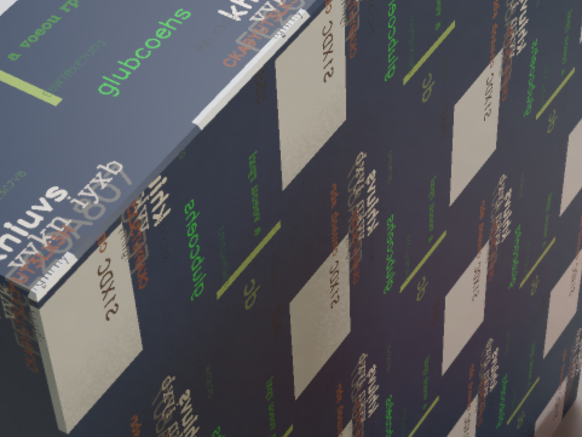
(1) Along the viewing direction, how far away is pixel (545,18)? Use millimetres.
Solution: 401 millimetres
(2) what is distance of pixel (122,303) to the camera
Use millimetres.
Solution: 281 millimetres
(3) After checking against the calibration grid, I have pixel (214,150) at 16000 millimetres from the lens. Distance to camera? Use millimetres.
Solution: It looks closer to 287 millimetres, so I'd double-check that 16000 millimetres.
